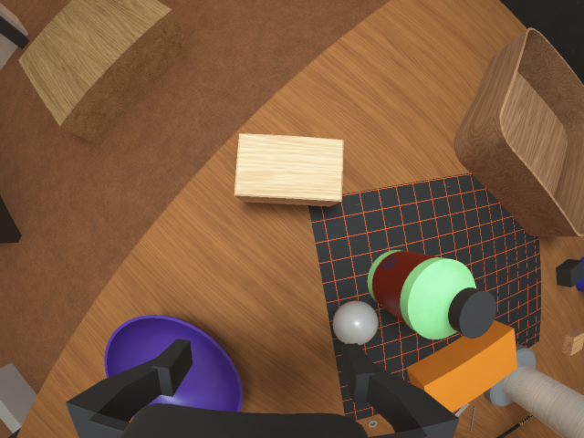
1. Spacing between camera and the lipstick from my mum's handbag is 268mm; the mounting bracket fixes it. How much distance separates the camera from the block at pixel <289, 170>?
Along the camera's viewing axis, the block at pixel <289, 170> is 220mm out.
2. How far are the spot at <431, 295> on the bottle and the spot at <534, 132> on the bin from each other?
In the real scene, the spot at <431, 295> on the bottle and the spot at <534, 132> on the bin are separated by 323mm, point to point.
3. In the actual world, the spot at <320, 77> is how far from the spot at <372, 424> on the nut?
Going straight from the spot at <372, 424> on the nut to the spot at <320, 77> covers 397mm.
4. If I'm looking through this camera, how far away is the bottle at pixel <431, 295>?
The camera sees the bottle at pixel <431, 295> at a depth of 169mm.
